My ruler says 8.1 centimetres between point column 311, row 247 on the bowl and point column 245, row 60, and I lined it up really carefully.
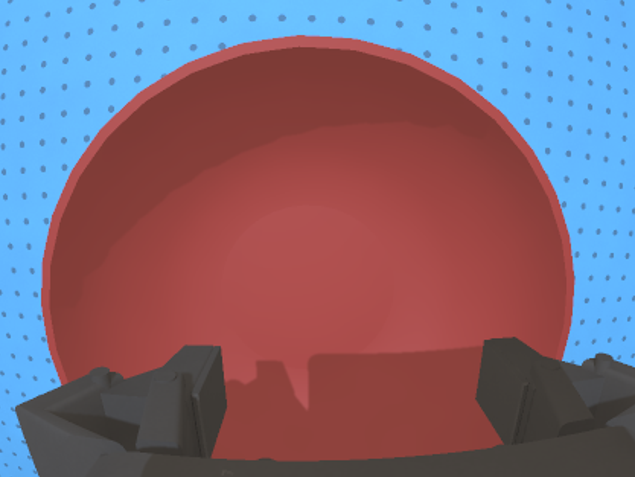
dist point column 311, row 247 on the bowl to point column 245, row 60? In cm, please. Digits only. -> 8.1
